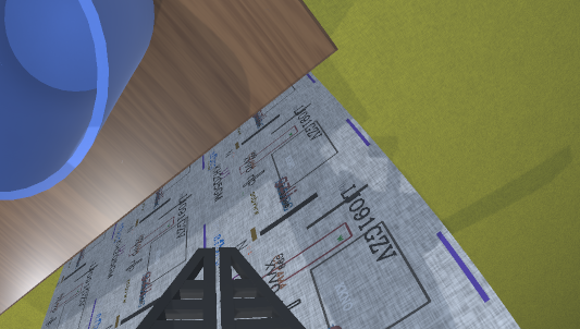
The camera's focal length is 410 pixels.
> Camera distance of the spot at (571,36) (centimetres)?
around 117.8 centimeters
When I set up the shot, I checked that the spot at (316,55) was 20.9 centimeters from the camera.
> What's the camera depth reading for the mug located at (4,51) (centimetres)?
around 16.1 centimeters
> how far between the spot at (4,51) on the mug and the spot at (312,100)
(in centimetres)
around 72.1 centimeters
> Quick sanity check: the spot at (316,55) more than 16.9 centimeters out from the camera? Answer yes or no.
yes
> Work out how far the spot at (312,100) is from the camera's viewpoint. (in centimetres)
around 85.2 centimeters
